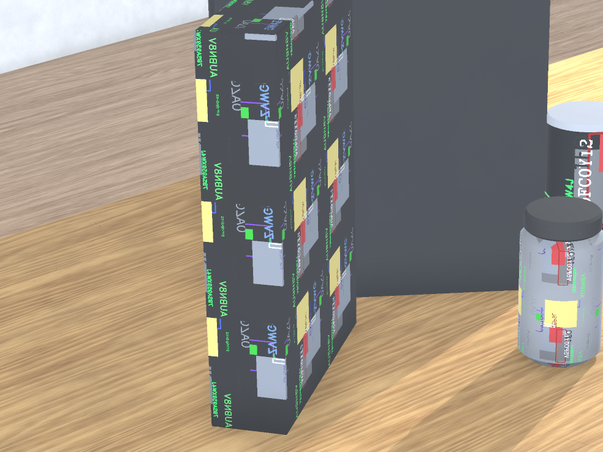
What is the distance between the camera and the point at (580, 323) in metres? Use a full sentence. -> Seen from the camera, the point at (580, 323) lies at a depth of 1.4 metres.
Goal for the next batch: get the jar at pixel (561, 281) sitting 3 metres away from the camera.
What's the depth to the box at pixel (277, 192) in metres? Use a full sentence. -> The distance between the lens and the box at pixel (277, 192) is 1.2 metres.
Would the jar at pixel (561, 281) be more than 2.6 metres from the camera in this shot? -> no
